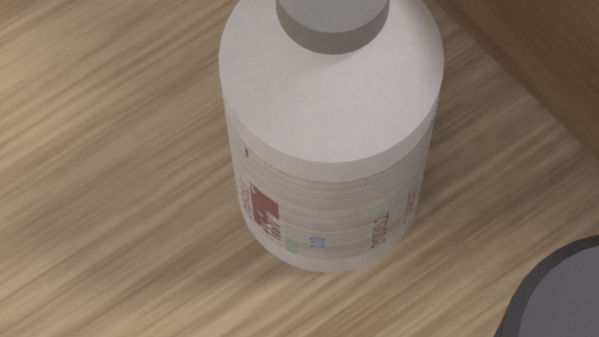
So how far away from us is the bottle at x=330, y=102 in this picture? The depth of the bottle at x=330, y=102 is 384 millimeters.
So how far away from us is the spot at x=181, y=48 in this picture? The distance from the camera to the spot at x=181, y=48 is 526 millimeters.
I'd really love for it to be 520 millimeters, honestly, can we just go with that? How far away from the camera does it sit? The distance between the lens and the spot at x=181, y=48 is 526 millimeters.
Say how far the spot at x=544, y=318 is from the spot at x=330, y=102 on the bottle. In the real scene, the spot at x=330, y=102 on the bottle and the spot at x=544, y=318 are separated by 80 millimeters, point to point.
